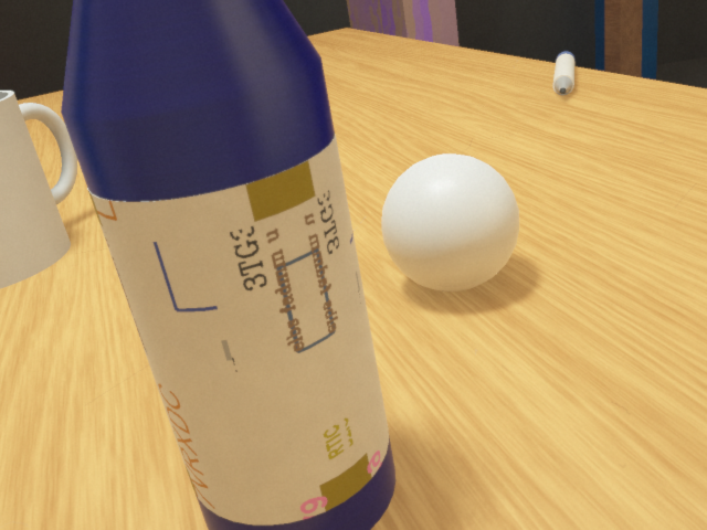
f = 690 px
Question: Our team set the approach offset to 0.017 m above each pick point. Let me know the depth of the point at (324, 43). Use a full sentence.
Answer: The point at (324, 43) has a depth from the camera of 1.032 m.

